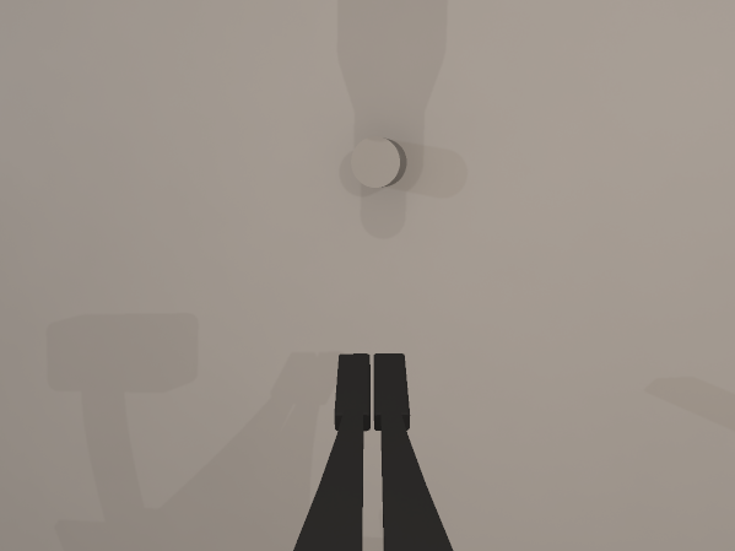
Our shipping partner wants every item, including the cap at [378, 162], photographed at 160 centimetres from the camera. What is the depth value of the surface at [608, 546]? 24.5 centimetres.
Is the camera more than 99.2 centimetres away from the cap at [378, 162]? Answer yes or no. No.
